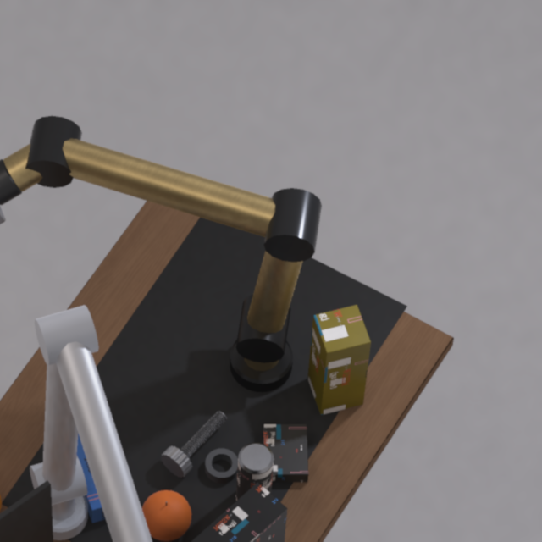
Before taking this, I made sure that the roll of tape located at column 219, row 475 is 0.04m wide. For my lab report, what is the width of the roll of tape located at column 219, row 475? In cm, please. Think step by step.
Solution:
True span = 4.0 cm, as given
There's nothing to calculate: the width is 4.0 cm.
